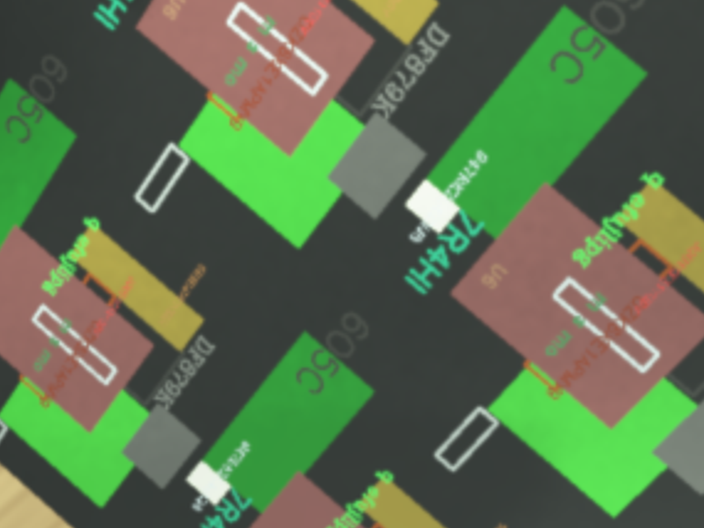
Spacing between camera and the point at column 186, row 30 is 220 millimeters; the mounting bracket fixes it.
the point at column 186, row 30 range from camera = 220 millimeters
